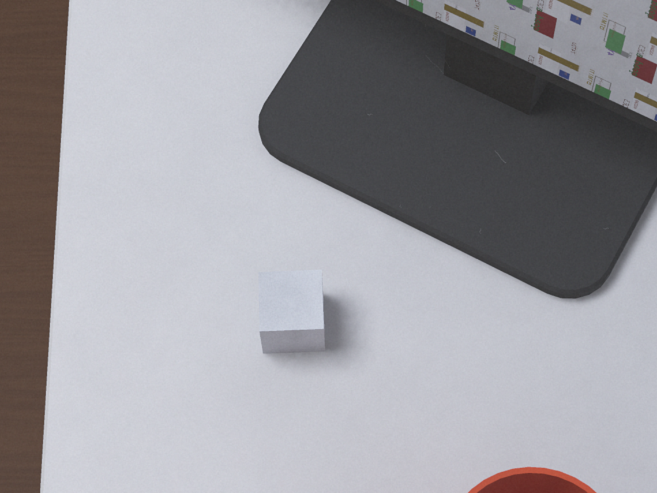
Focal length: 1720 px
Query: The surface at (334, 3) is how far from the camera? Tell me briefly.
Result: About 1.016 metres from the camera.
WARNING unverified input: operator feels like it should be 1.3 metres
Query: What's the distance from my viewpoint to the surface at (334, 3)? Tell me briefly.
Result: 1.016 metres, roughly.
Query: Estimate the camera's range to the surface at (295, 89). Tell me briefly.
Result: Looks like 0.993 metres.
